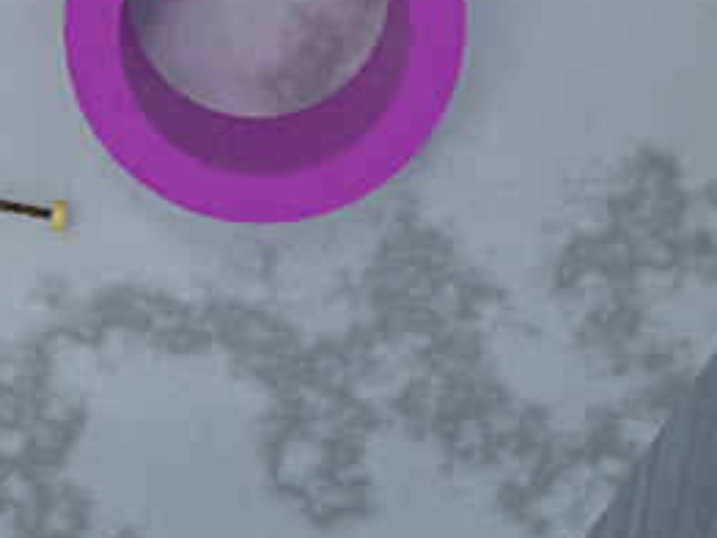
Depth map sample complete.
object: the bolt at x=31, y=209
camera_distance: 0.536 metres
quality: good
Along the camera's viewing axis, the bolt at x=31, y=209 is 0.536 metres out.
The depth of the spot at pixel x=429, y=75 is 0.475 metres.
